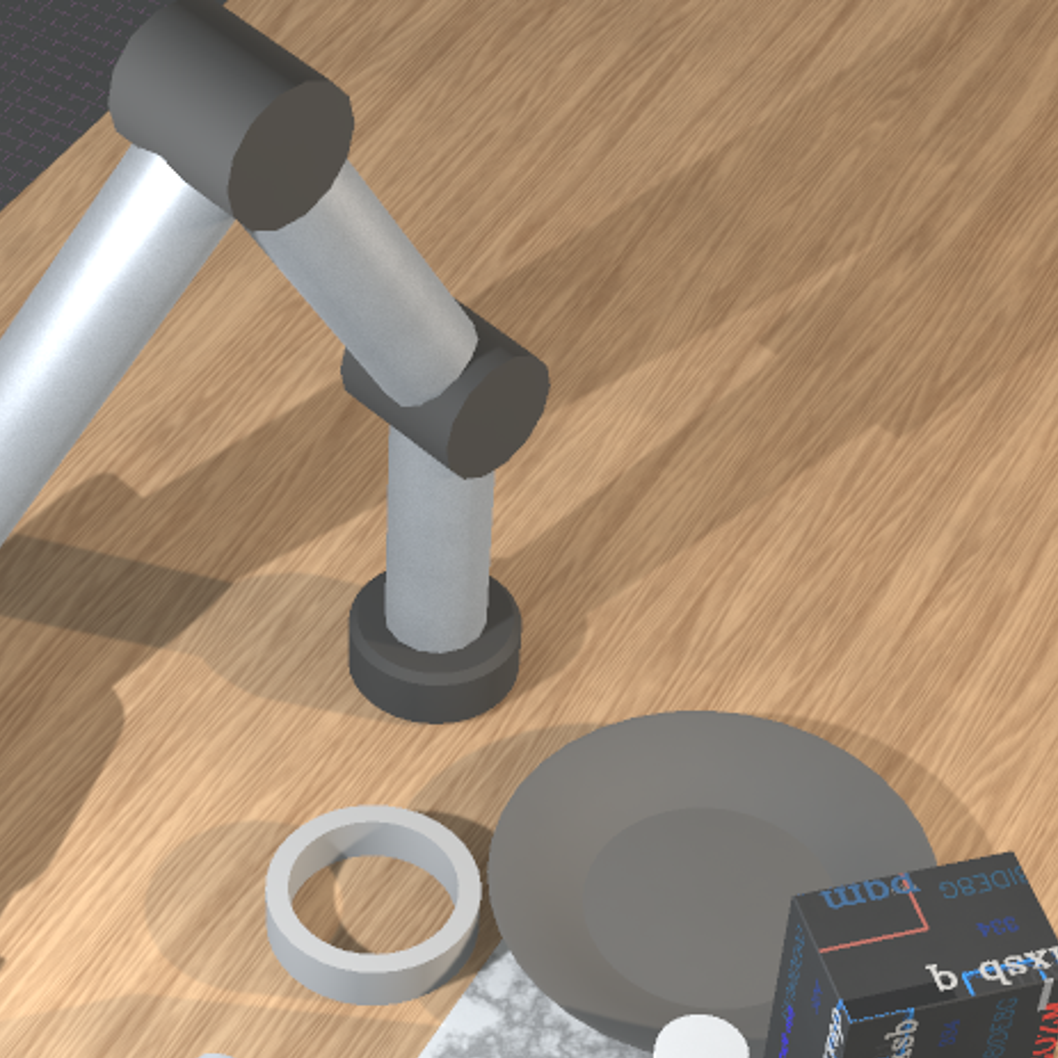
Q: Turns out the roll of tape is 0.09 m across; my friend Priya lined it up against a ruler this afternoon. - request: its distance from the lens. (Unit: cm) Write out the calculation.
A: True span ~ 9.0 cm (given)
Edge pixels: (266, 904), (478, 904)
Span in pixels = 478 - 266 = 212 px
Focal length ~ 3210 px
Distance = focal length * true span / span in pixels = 3210 * 9.0 / 212 = 136.3 cm
